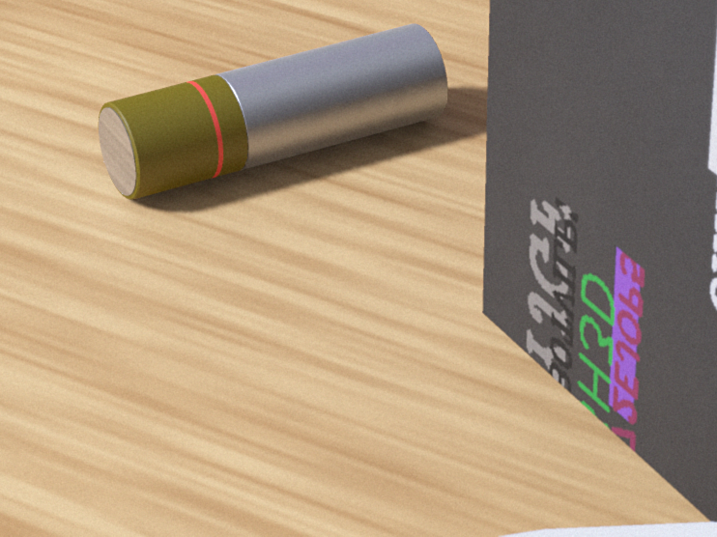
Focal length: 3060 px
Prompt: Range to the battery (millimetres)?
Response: around 435 millimetres

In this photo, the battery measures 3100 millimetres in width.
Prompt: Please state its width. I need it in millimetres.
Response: About 14 millimetres, going by the photo. Is 3100 millimetres a typo?

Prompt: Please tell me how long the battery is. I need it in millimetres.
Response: around 52 millimetres

